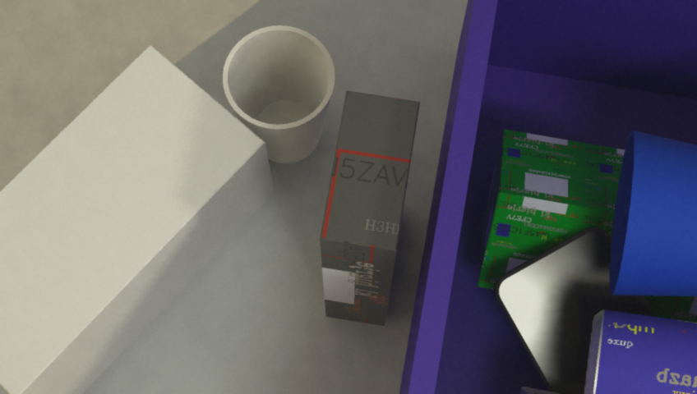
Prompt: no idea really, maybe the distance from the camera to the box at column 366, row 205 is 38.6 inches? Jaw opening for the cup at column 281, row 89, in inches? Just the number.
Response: 2.7

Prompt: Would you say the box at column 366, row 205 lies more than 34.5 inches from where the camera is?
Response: No.

